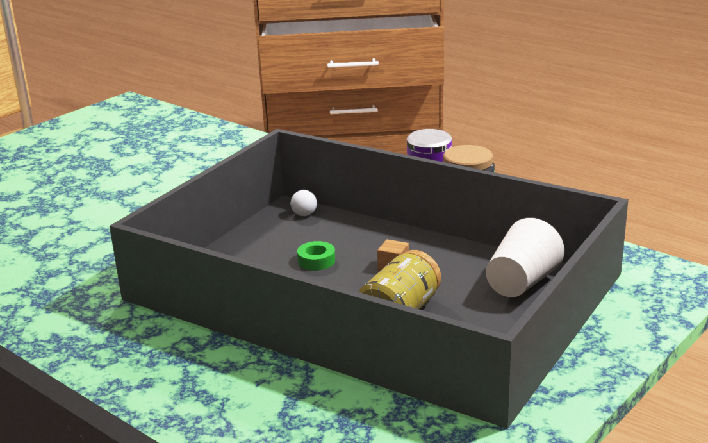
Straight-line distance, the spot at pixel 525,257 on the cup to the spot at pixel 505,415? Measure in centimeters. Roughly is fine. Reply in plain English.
Straight-line distance, the spot at pixel 525,257 on the cup to the spot at pixel 505,415: 28 centimeters.
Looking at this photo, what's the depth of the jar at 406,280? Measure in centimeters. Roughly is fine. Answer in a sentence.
Measured from the camera, the jar at 406,280 is 132 centimeters away.
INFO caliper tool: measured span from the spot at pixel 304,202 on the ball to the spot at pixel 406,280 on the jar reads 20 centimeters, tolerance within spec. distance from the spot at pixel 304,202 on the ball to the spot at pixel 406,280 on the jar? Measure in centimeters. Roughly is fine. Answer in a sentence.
The straight-line distance between the spot at pixel 304,202 on the ball and the spot at pixel 406,280 on the jar is 20 centimeters.
